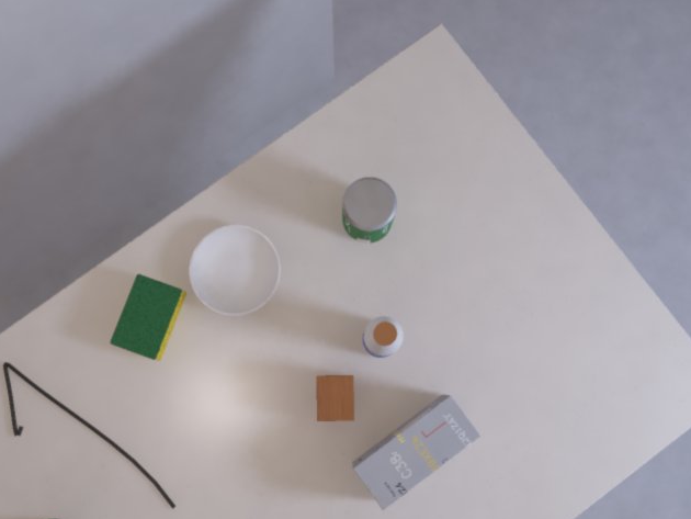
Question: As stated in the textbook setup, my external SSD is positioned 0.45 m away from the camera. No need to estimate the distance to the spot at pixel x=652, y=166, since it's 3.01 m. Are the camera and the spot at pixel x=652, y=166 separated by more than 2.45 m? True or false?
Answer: True.

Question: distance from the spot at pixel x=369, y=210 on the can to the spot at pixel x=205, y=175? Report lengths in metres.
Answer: 1.57 m.

